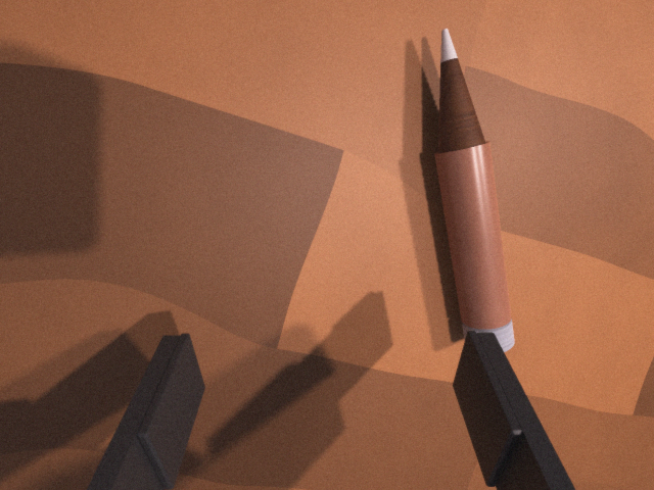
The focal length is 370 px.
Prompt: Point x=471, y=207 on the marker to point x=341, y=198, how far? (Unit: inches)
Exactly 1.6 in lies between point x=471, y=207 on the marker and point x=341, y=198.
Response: 1.6

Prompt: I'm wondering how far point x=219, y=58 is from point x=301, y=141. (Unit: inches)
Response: 1.2

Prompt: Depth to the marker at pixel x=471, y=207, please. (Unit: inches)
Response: 4.5

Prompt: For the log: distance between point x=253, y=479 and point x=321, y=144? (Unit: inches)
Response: 4.6

